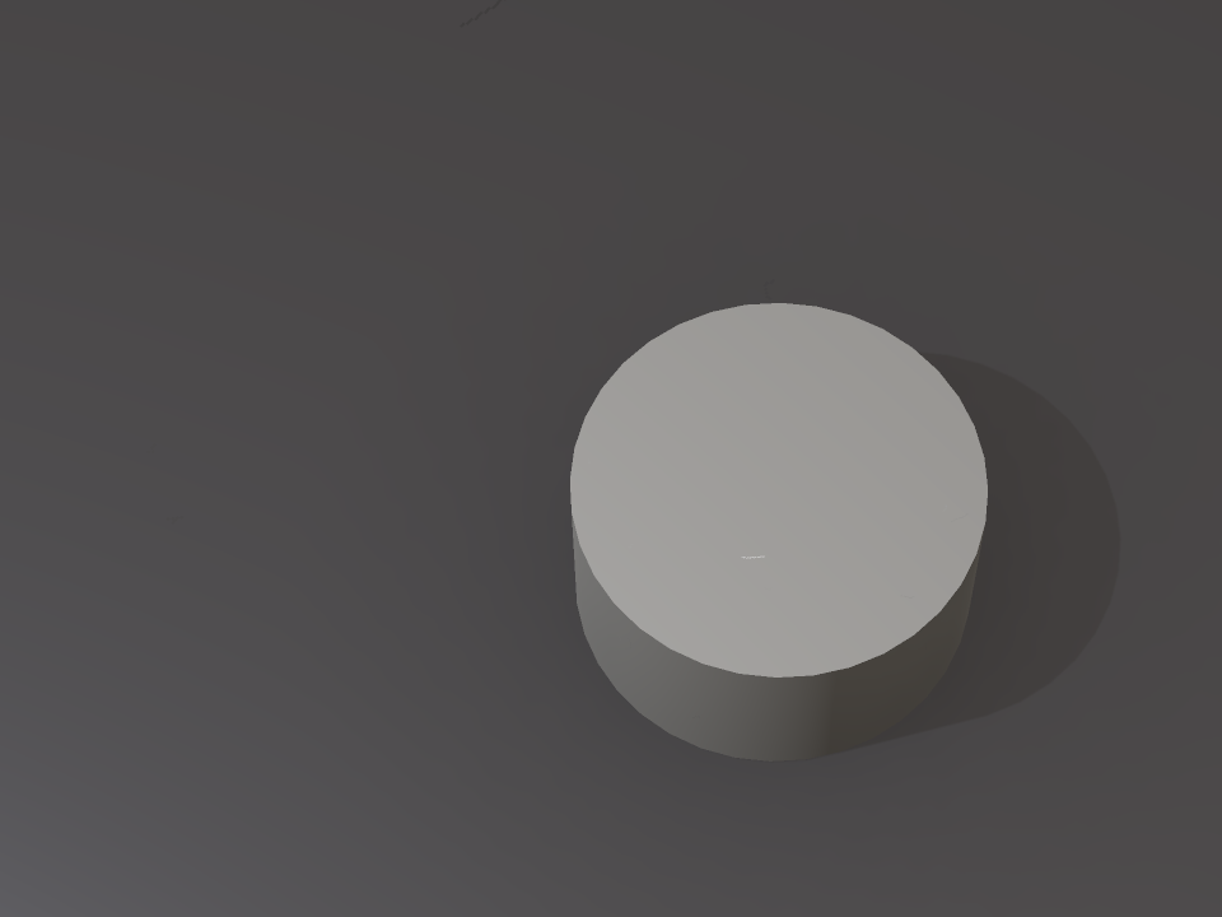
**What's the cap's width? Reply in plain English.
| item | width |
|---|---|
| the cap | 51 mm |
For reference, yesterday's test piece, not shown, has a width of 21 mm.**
Using the given value, 51 mm.

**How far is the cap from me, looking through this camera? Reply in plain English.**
431 mm from the camera.

